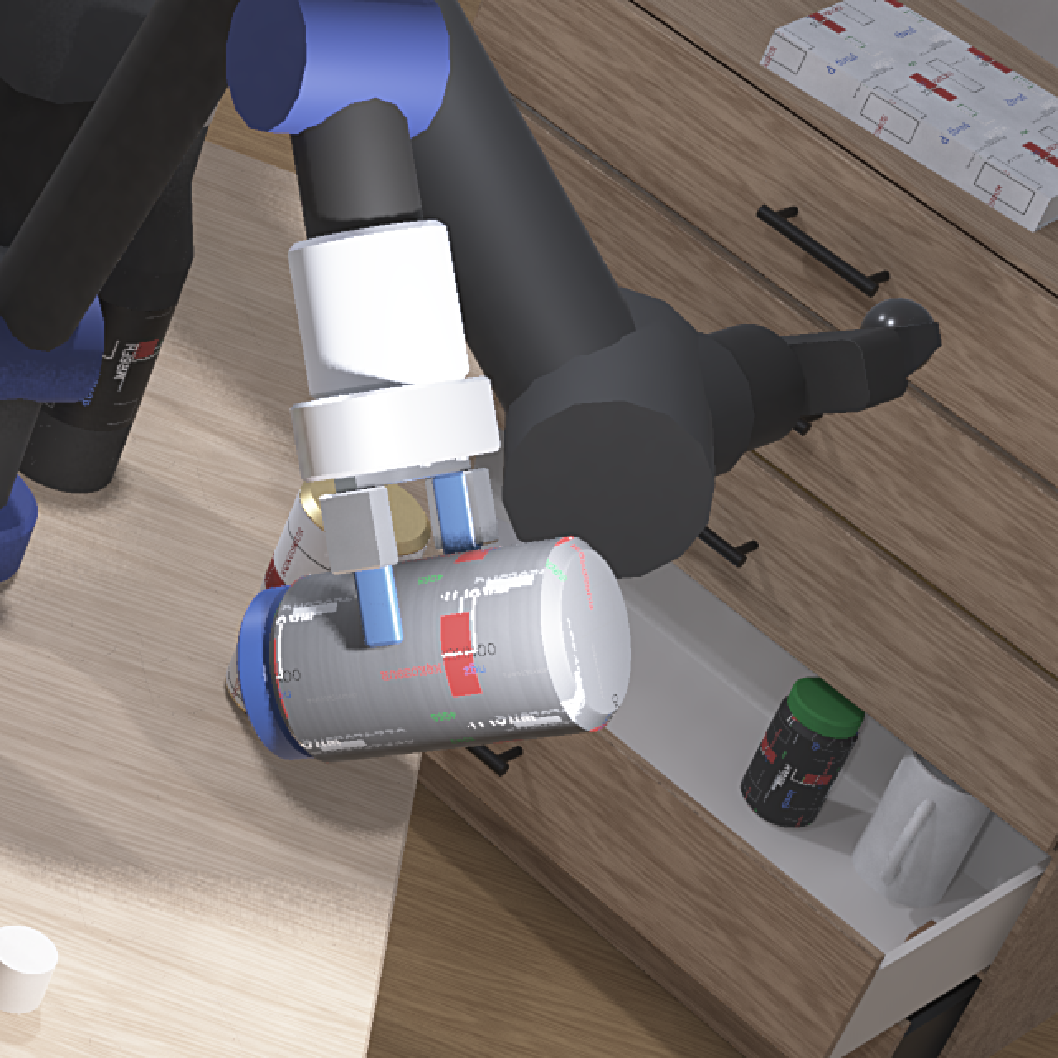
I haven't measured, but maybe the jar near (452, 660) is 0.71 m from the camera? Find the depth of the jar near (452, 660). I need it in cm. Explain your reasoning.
Actual size ≈ 7.4 cm
Endpoints: (422, 560), (445, 747)
Size in pixels = √((445 - 422)² + (747 - 560)²) = 188 px
Focal length ≈ 3800 px
Distance = focal length · actual size / size in pixels = 3800 · 7.4 / 188 = 149.6 cm
